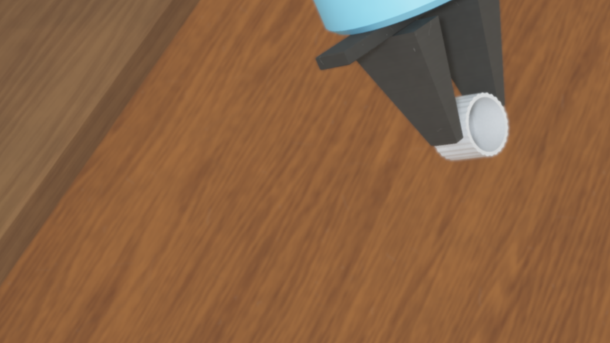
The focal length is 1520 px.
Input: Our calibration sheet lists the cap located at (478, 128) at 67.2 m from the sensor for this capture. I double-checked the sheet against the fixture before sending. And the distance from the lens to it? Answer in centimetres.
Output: Roughly 67.2 centimeters. The 67.2 m figure must have the wrong number or unit.
